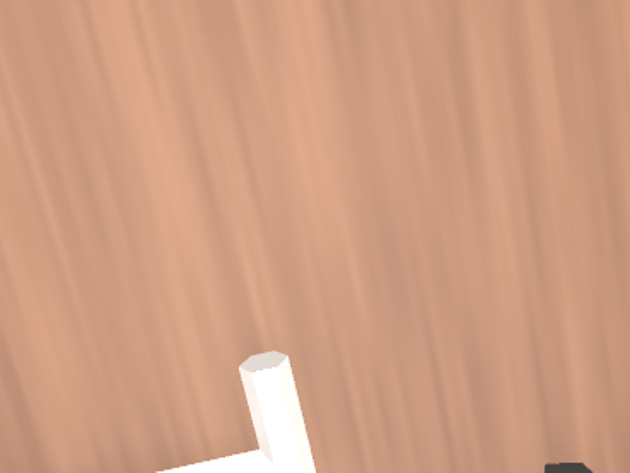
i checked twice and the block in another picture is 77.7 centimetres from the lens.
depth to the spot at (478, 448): 11.8 centimetres
